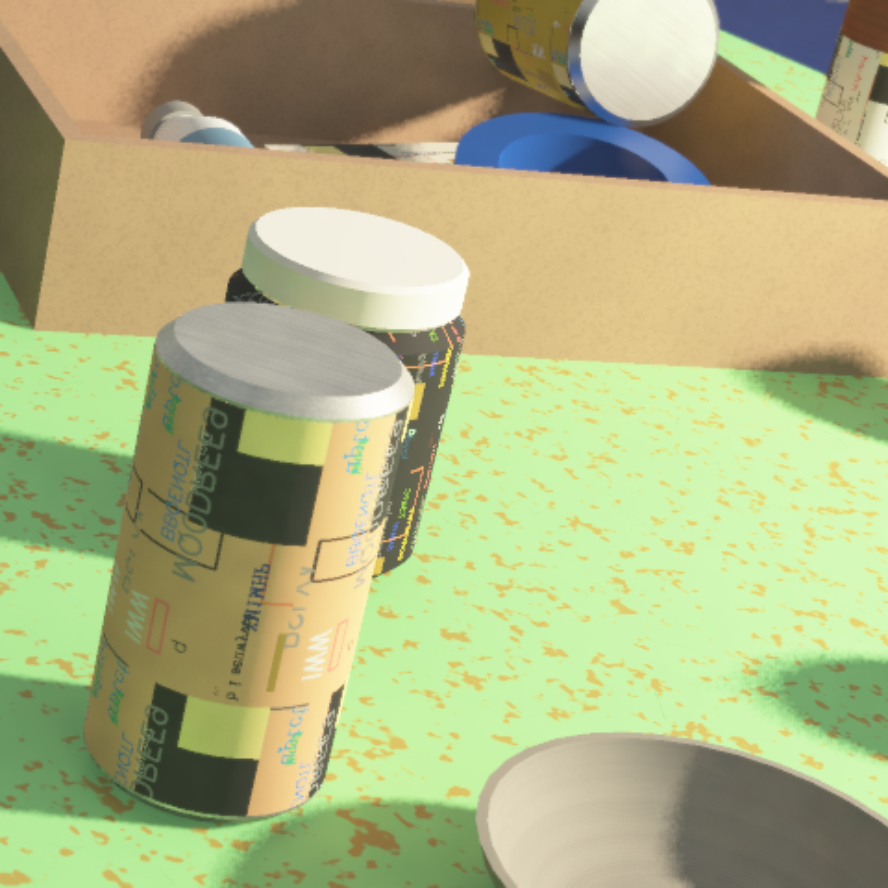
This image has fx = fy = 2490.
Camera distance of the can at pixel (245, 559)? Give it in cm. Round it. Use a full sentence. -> The depth of the can at pixel (245, 559) is 61cm.
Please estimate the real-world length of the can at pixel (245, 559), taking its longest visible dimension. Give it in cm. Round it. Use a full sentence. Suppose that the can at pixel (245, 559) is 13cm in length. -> Along its longest axis, the can at pixel (245, 559) measures 13cm.
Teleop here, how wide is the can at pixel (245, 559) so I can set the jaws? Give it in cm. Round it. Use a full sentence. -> Edge to edge, the can at pixel (245, 559) spans 6cm.
